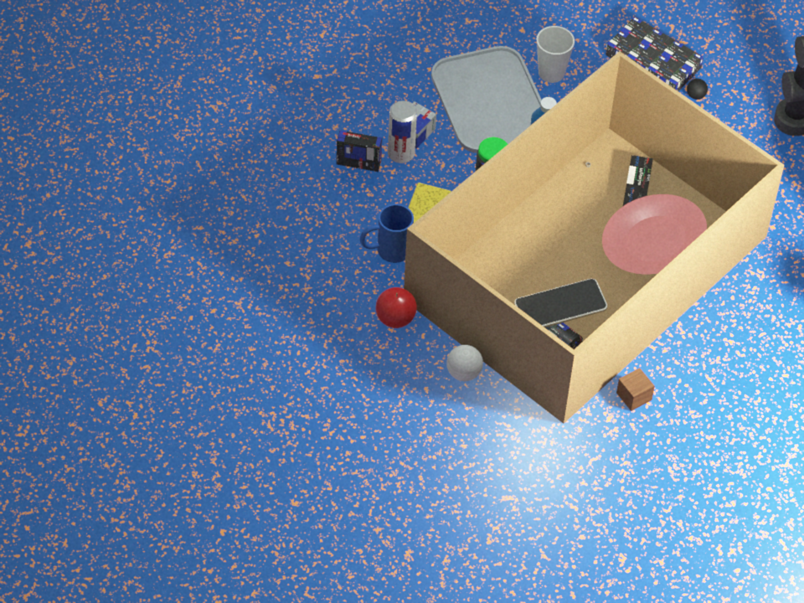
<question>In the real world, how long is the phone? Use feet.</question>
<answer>0.5</answer>
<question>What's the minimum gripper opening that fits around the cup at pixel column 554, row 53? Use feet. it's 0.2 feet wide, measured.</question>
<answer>0.2</answer>
